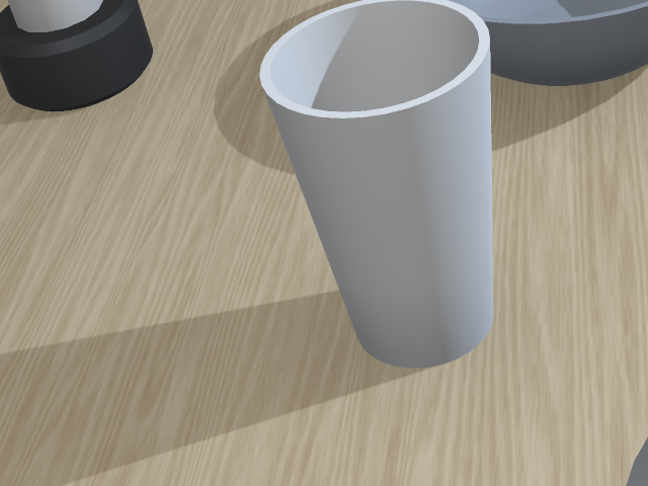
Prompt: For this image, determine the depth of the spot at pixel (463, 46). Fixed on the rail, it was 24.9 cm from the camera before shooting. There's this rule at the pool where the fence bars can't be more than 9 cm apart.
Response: 24.9 cm.

